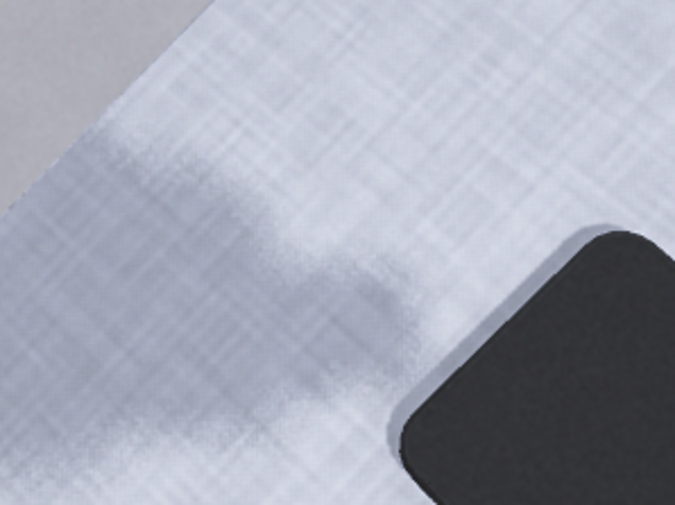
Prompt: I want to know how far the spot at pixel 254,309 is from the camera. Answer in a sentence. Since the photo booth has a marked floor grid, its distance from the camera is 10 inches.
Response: The spot at pixel 254,309 is at a depth of 10 inches.

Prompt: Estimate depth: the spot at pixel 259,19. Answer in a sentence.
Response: Seen from the camera, the spot at pixel 259,19 lies at a depth of 11 inches.

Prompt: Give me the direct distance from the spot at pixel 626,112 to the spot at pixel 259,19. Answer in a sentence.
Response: The distance from the spot at pixel 626,112 to the spot at pixel 259,19 is 3.8 inches.

